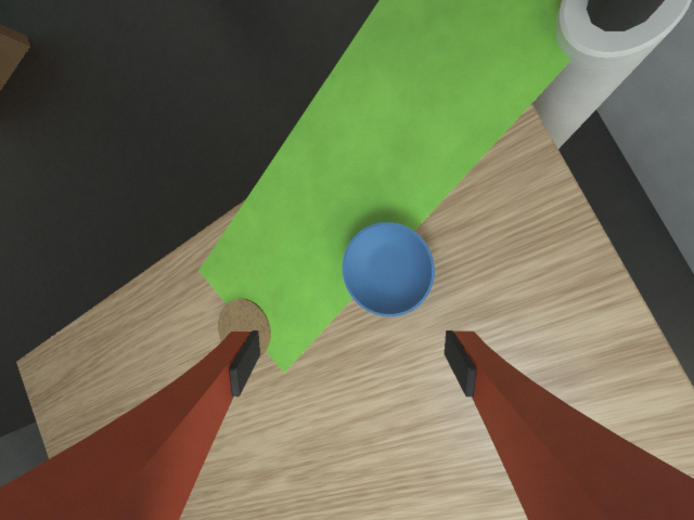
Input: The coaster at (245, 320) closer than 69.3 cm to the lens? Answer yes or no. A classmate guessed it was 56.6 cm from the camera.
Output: Yes
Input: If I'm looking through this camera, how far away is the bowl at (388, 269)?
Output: Roughly 36.8 cm
